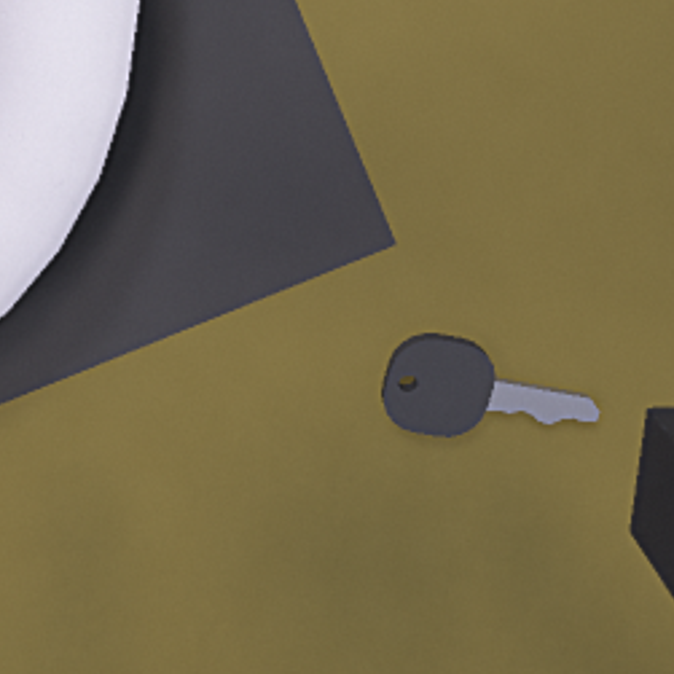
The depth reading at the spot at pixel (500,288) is 7.2 inches.
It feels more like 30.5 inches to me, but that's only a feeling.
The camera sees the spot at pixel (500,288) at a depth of 7.2 inches.
